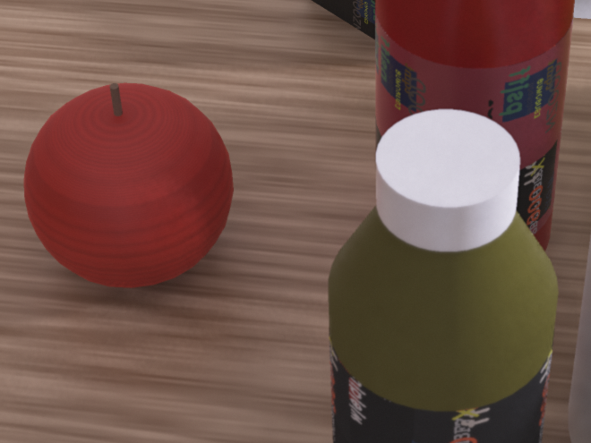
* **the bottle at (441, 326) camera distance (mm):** 342
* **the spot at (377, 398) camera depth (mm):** 359
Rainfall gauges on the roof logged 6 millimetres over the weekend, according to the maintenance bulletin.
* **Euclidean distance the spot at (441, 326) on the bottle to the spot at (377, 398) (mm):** 27
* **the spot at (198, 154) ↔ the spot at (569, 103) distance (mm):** 147
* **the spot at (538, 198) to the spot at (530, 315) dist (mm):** 123
